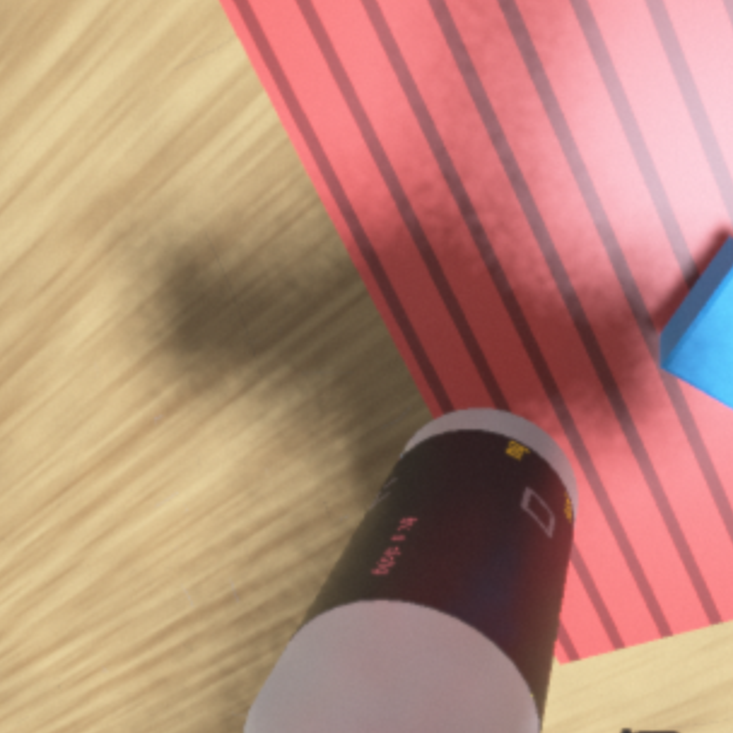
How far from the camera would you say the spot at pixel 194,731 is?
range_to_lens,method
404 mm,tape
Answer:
404 mm.
